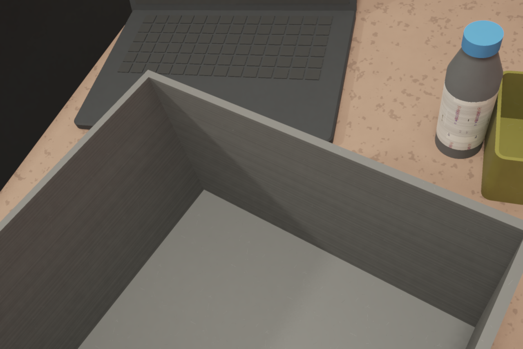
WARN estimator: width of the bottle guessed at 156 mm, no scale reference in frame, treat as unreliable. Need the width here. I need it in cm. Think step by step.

Distance from the camera ≈ 44.4 cm
Edges: (444, 81), (496, 96)
Span in the image = √((496 - 444)² + (96 - 81)²) = 54 px
Focal length ≈ 510 px
True span = distance from the camera × span in the image / focal length = 44.4 × 54 / 510 = 4.7 cm
